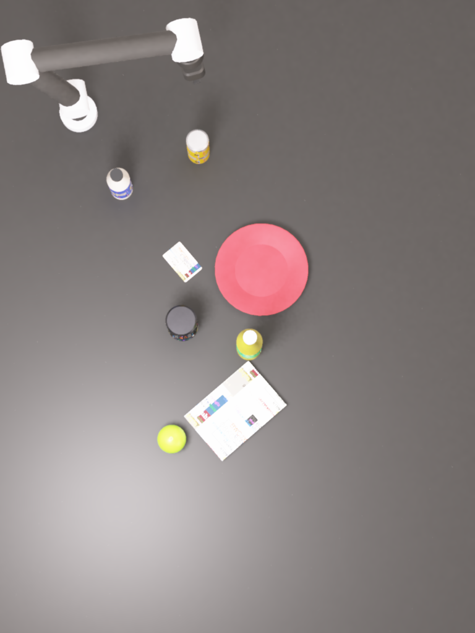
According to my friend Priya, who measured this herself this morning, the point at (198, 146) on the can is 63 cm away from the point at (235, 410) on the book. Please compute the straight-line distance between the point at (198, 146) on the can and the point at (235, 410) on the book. 63 cm
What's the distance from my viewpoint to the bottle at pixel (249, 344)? 309 cm
